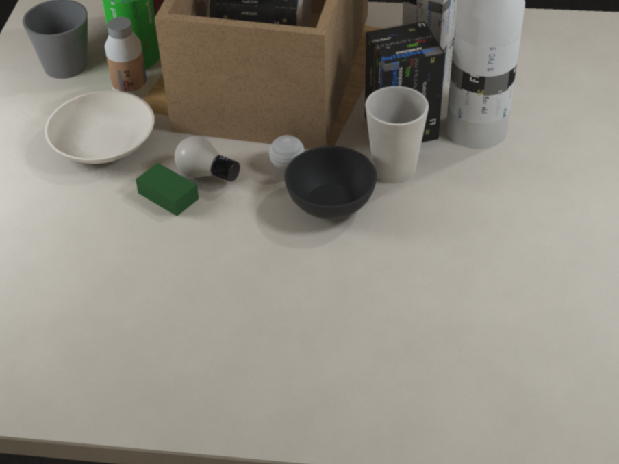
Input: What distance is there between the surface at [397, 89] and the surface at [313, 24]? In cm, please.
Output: Somewhere around 30 centimetres.
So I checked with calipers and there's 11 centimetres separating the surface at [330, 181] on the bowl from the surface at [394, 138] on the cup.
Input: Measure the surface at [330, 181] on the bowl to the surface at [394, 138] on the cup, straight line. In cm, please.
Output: I'll go with the given 11 centimetres.
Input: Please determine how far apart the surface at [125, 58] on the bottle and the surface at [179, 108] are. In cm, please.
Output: 11 centimetres
